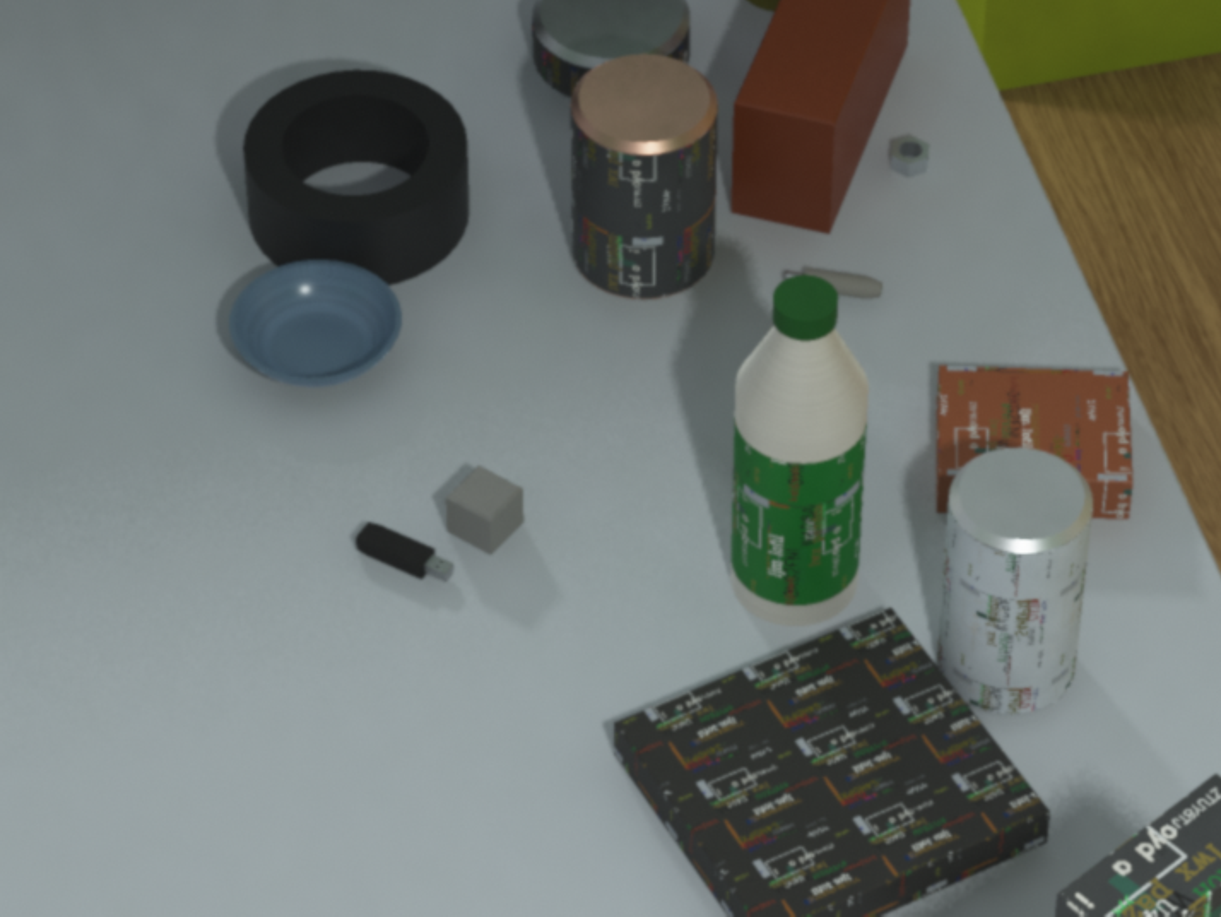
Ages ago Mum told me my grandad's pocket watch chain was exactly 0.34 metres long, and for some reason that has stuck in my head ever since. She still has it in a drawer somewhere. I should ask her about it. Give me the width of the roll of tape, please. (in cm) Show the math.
Depth ≈ 240.7 cm
Opposite edges: (245, 177), (467, 177)
Span in pixels = 467 − 245 = 222 px
Focal length ≈ 4690 px
Real span = depth × span in pixels ÷ focal length = 240.7 × 222 ÷ 4690 = 11.4 cm
